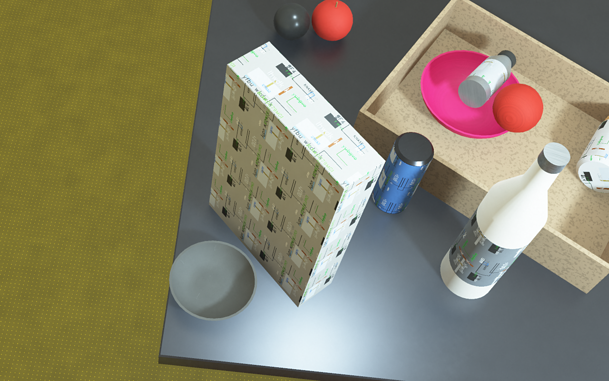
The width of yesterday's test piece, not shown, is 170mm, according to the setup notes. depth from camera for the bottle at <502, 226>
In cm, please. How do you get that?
Actual size ≈ 7.4 cm
Endpoints: (483, 198), (532, 239)
Apparent size = √((532 − 483)² + (239 − 198)²) = 64 px
Focal length ≈ 850 px
Distance from the camera = focal length × actual size ÷ apparent size = 850 × 7.4 ÷ 64 = 98.3 cm
